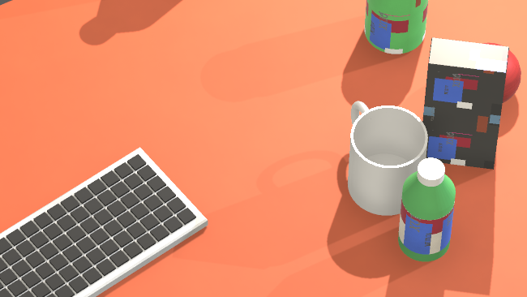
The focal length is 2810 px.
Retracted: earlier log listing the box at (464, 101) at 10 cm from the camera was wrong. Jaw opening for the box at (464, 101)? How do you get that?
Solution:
Distance from the camera ≈ 318.5 cm
Edges: (425, 98), (501, 108)
Size in pixels = √((501 − 425)² + (108 − 98)²) = 77 px
Real size = distance from the camera × size in pixels / focal length = 318.5 × 77 / 2810 = 8.7 cm
